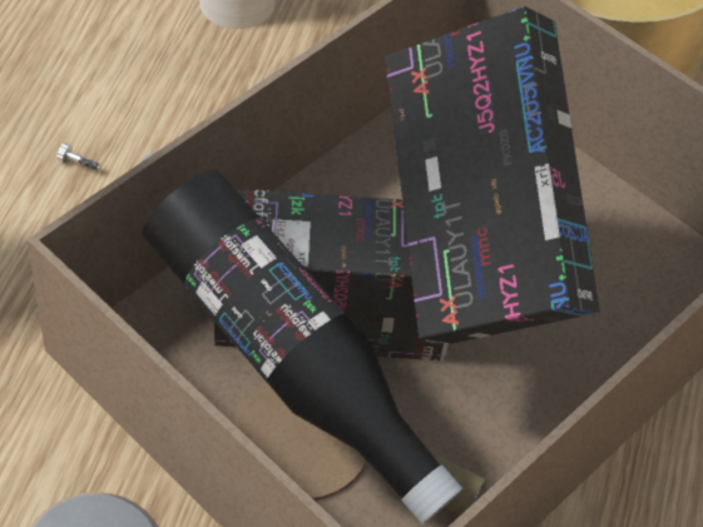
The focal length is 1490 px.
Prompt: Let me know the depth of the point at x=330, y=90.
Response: Approximately 1.031 m.

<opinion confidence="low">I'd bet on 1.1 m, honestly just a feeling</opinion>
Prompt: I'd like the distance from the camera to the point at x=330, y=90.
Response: Approximately 1.031 m.

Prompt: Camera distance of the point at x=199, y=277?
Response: Approximately 0.852 m.

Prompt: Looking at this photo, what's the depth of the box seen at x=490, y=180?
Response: Approximately 0.864 m.

